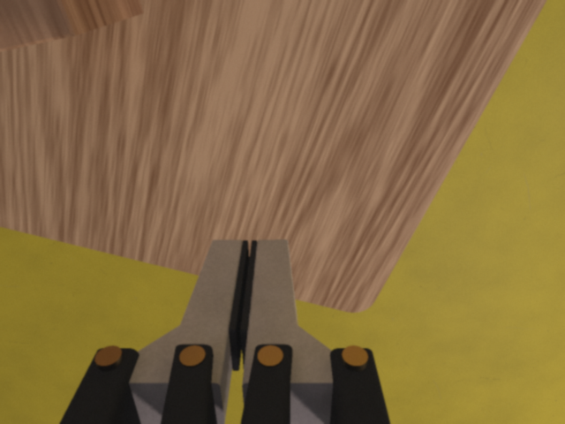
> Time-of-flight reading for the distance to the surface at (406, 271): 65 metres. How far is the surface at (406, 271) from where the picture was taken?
That 65 metres doesn't fit this picture. I'd estimate 0.253 metres.
